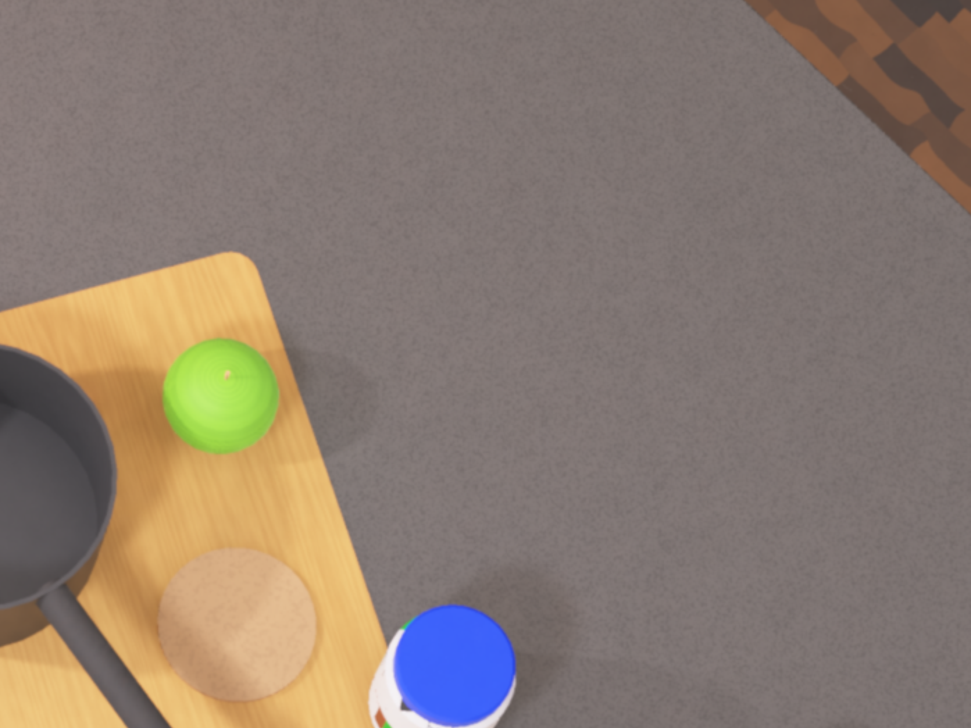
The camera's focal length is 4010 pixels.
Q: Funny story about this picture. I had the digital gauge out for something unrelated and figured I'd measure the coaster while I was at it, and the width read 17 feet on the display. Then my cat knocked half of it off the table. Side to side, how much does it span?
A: I think there's been a mix-up: it looks like 0.3 feet, not 17 feet.
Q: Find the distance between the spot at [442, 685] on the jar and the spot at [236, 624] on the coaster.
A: Around 0.5 feet
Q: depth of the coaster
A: Around 8.1 feet
